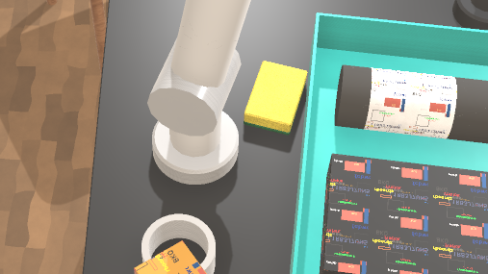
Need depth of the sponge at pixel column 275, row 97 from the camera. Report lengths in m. Approx. 1.25 metres.
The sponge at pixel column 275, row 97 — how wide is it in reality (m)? Approx. 0.07 metres.
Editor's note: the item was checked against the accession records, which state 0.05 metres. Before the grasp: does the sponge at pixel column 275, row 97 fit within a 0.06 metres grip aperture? Yes.
